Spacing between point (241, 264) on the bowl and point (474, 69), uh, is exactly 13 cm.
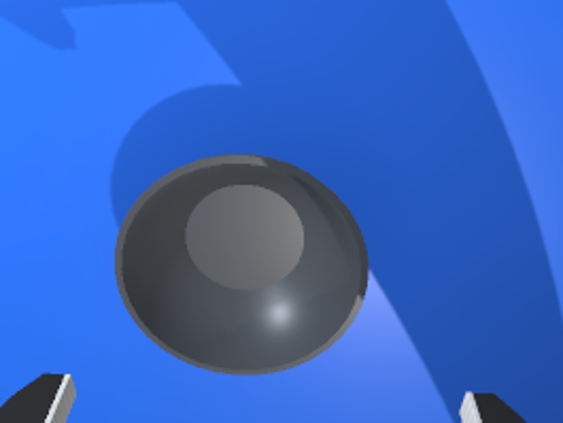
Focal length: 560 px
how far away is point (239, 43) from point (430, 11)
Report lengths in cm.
7.5 cm.
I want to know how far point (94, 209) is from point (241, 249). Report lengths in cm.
6.8 cm.
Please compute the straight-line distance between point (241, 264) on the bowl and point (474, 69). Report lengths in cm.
13 cm.
